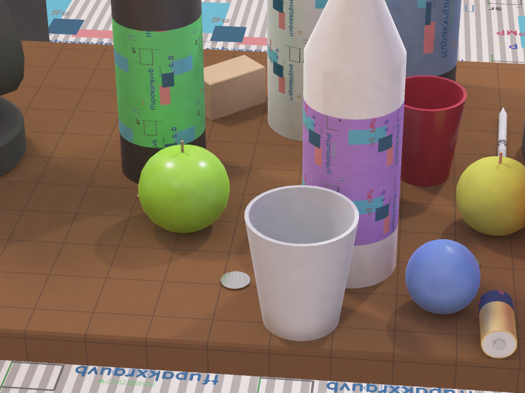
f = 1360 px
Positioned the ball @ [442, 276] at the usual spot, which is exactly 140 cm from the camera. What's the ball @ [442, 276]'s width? About 7.7 cm
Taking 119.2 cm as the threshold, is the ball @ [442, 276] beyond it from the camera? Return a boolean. True
